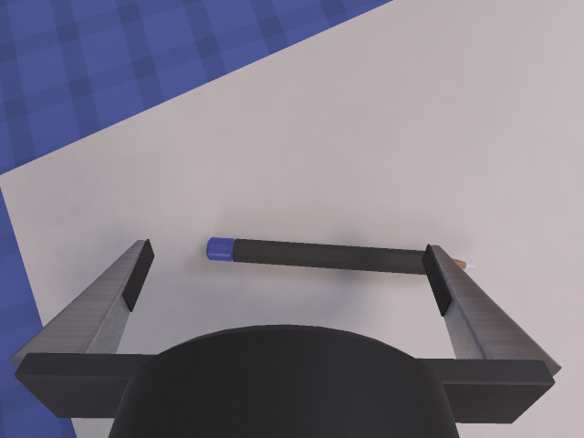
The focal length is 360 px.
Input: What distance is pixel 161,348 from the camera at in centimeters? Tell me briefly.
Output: Around 16cm.
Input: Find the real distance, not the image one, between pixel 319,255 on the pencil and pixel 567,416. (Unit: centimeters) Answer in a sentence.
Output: I get 12cm.
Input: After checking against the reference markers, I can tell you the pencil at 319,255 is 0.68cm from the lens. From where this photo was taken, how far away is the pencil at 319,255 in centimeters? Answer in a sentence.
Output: I think there's been a mix-up: it looks like 16cm, not 0.68cm.
